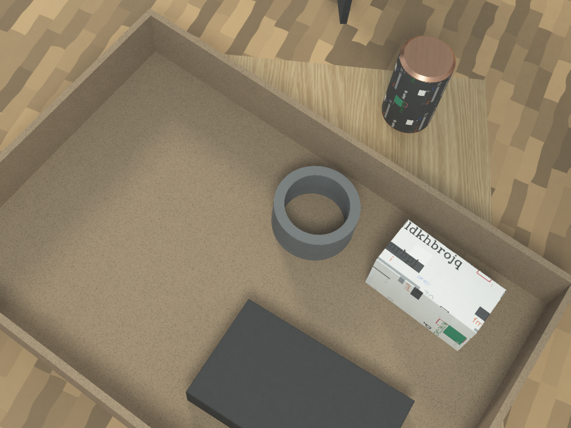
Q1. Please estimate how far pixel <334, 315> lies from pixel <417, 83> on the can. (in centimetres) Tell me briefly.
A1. Estimated: 28.3 cm.

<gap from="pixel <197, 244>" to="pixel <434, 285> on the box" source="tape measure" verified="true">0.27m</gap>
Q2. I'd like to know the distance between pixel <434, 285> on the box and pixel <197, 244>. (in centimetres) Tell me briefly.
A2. Straight line: 27 cm.

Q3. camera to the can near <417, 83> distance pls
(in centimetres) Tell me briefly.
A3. 87 cm from the camera.

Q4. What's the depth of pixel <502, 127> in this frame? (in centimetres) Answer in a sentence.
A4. The depth is 98.3 cm.

